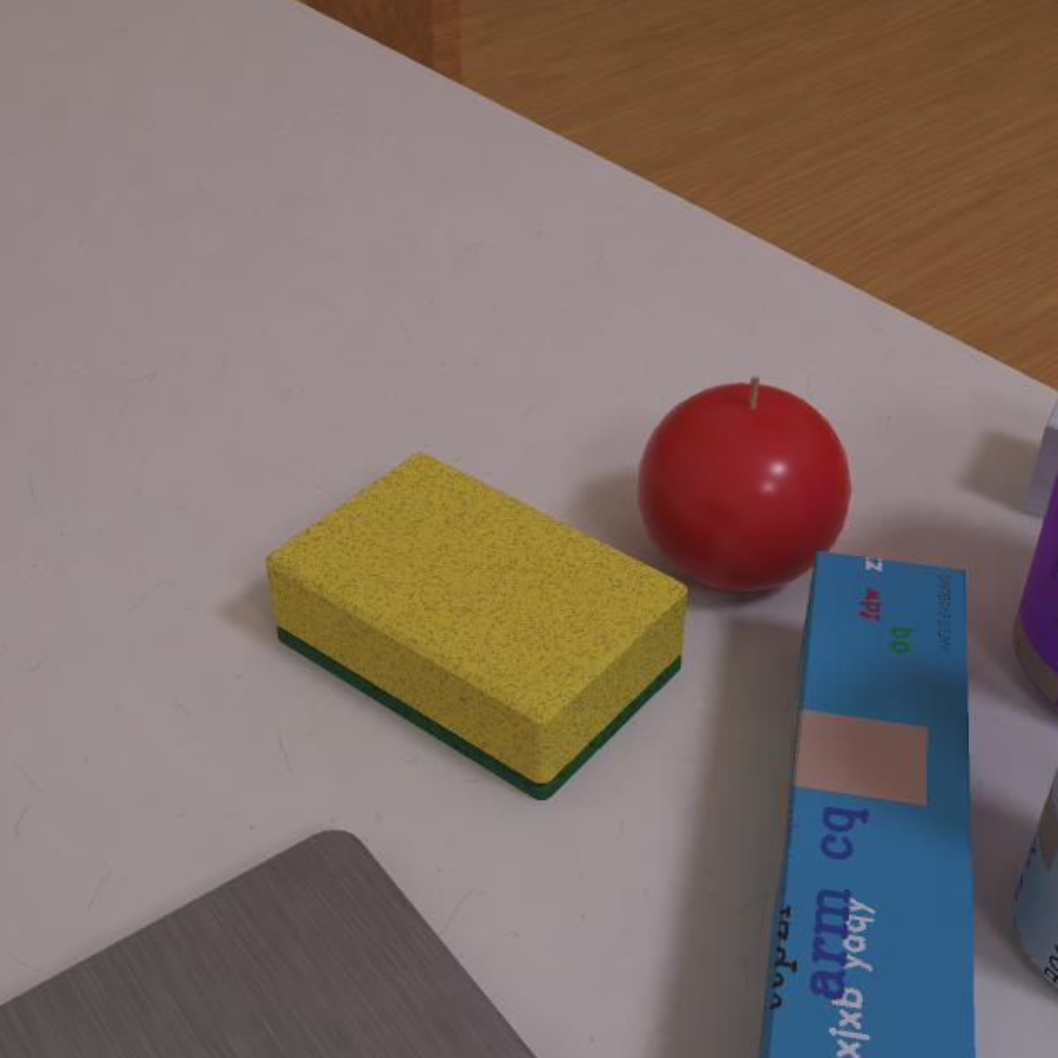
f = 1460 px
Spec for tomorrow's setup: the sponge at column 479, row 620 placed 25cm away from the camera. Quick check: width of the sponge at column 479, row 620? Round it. About 7cm
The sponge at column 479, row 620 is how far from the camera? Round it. About 41cm
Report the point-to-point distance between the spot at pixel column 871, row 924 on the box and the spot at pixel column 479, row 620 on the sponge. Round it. About 14cm
